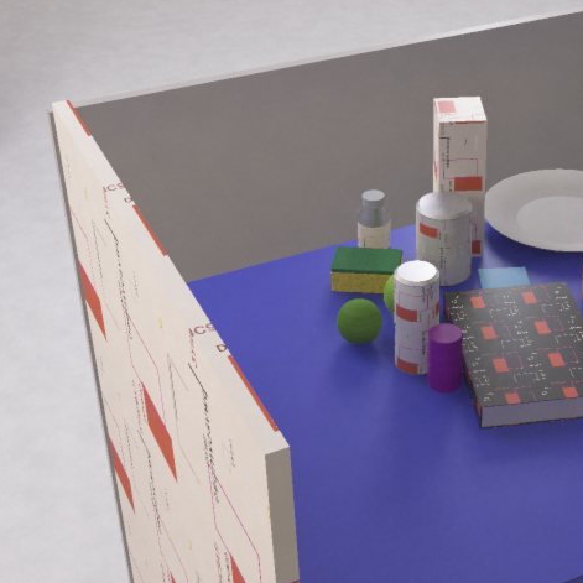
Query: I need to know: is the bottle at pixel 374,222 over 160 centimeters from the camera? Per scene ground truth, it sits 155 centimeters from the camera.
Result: No
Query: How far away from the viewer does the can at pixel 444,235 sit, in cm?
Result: 149 centimeters
